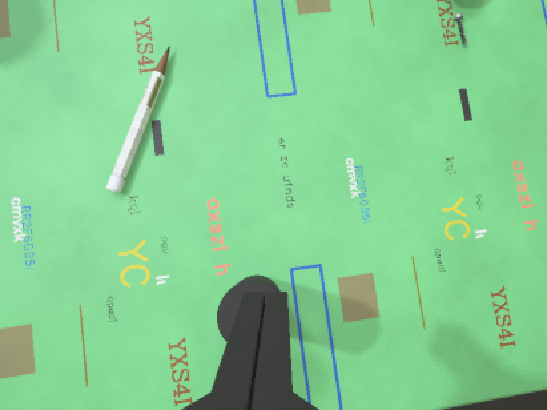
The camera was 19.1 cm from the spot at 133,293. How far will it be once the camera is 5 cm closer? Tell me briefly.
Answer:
That would be 14.1 cm.
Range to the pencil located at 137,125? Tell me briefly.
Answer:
The camera is 19.5 cm from the pencil located at 137,125.
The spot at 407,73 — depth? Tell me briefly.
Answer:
Depth: 20.8 cm.
